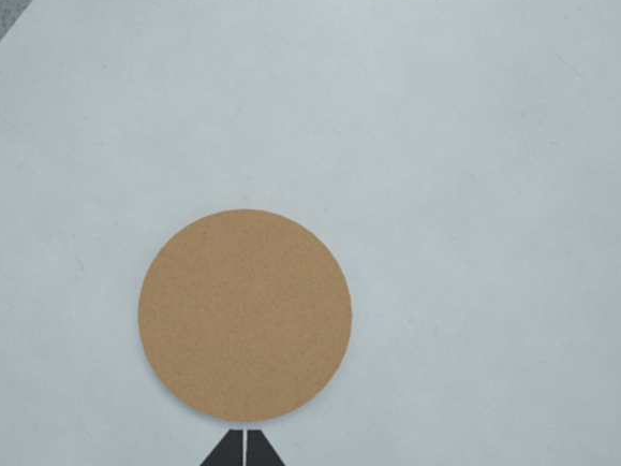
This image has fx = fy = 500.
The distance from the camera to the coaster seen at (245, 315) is 22.8cm.
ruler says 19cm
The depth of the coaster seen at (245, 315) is 19cm.
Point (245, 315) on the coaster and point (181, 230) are 4.1cm apart.
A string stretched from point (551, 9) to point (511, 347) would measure 13.1cm.
